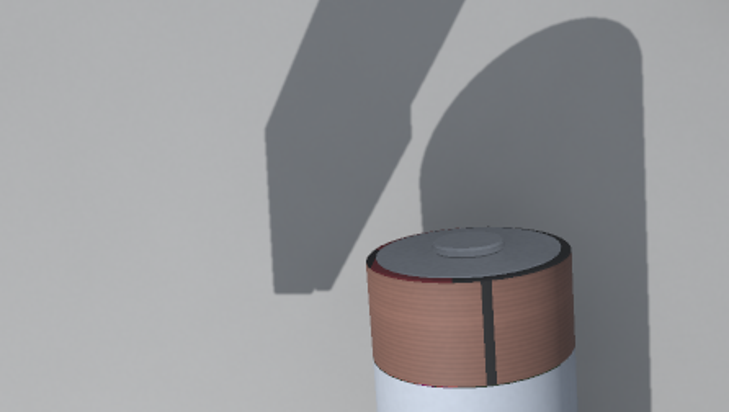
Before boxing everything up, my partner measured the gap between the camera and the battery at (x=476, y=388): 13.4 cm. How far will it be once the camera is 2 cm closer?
11.4 cm.

